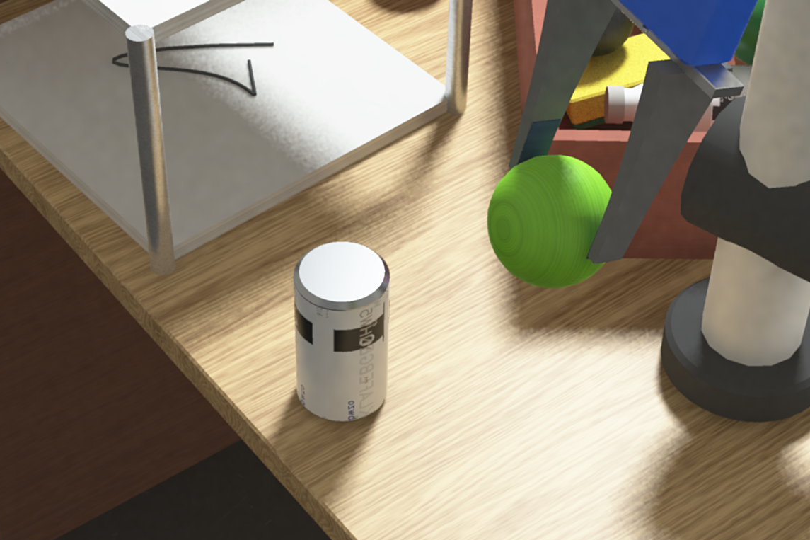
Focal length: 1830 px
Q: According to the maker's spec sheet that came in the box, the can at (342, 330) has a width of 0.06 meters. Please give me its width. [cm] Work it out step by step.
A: Physical size = 6.0 cm, as given
So the width is 6.0 cm.
